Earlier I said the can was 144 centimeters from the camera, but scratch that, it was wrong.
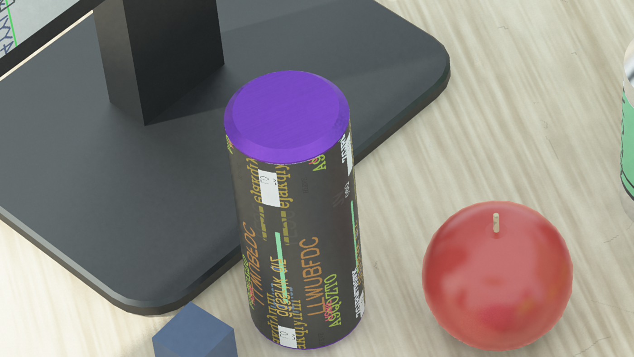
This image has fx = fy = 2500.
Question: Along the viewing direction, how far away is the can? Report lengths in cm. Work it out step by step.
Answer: True size: about 5.2 cm
Edge pixels: (236, 215), (356, 205)
Apparent size = sqrt((356 - 236)^2 + (215 - 205)^2) = 120 px
Distance from the camera = focal length * true size / apparent size = 2500 * 5.2 / 120 = 108.3 cm
